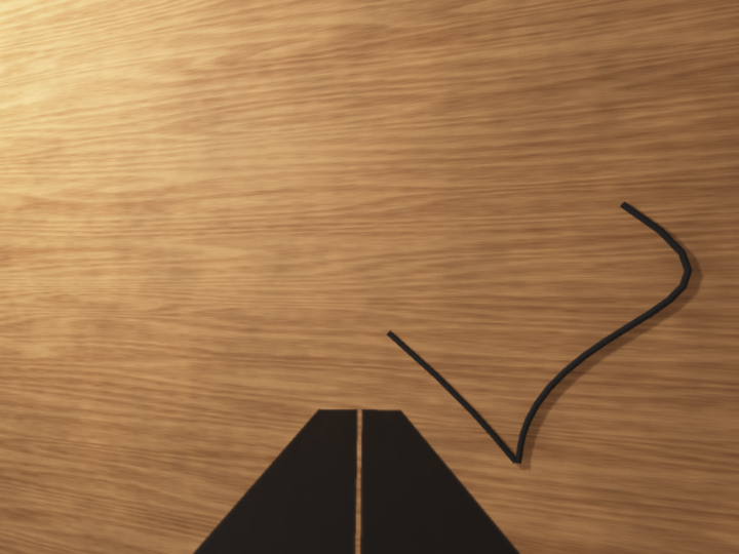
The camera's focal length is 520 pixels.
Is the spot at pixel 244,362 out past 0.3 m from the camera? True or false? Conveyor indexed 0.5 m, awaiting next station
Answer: true
